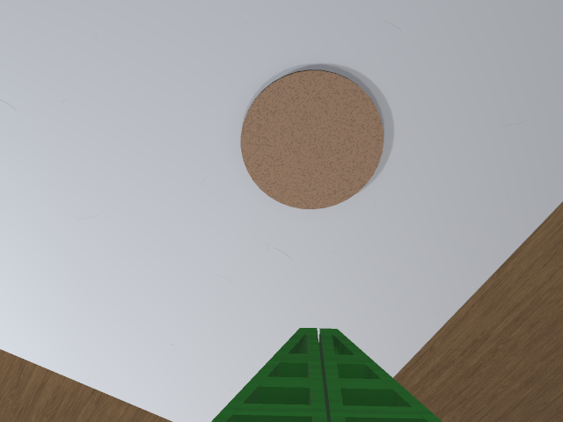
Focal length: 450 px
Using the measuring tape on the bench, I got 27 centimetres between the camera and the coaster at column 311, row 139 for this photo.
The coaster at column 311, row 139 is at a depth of 27 centimetres.
